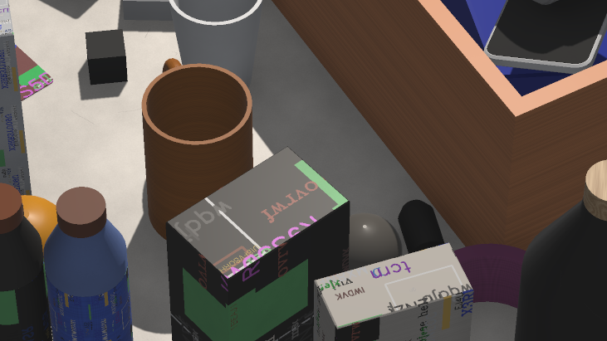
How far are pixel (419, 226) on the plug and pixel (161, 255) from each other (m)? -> 0.17
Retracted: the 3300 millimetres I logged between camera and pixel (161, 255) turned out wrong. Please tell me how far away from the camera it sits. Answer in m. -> 1.79
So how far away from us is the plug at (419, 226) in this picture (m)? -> 1.77
